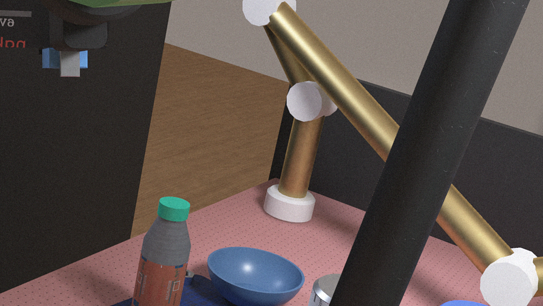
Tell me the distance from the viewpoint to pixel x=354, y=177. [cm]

131.5 cm.

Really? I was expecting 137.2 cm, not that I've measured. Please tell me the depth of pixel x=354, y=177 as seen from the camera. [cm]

131.5 cm.

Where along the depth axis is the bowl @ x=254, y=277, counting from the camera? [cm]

98.3 cm.

